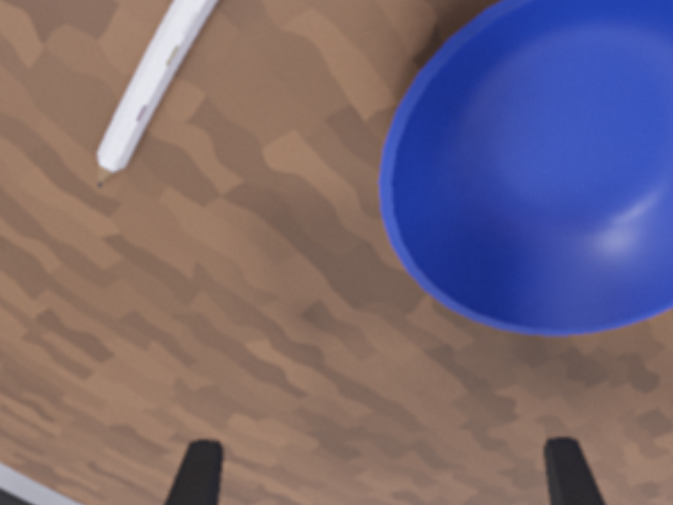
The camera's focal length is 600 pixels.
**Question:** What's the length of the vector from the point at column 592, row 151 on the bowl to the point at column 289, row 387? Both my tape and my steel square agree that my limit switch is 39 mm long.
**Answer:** Around 163 mm.

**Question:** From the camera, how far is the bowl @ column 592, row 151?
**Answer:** Around 164 mm.

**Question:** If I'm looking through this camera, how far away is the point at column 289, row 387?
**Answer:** Around 261 mm.

